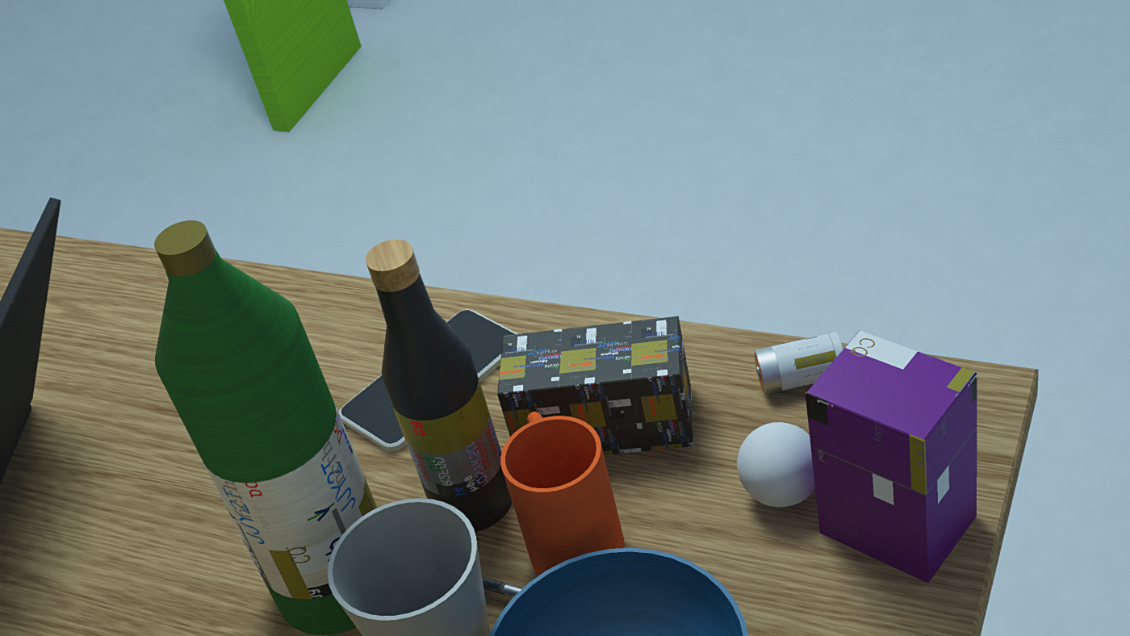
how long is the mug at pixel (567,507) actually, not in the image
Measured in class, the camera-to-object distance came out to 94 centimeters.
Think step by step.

Depth = 94.0 cm (from the question)
Endpoints: (537, 412), (582, 555)
Size in the image = √((582 − 537)² + (555 − 412)²) = 150 px
Focal length ≈ 1470 px
Physical size = depth × size in the image / focal length = 94.0 × 150 / 1470 = 9.6 cm
